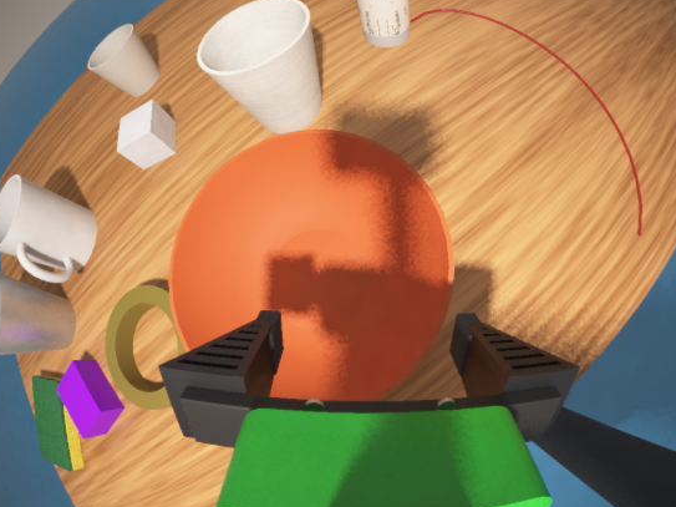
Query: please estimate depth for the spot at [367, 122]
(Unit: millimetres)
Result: 278
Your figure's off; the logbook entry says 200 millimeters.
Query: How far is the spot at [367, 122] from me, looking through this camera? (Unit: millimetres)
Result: 200
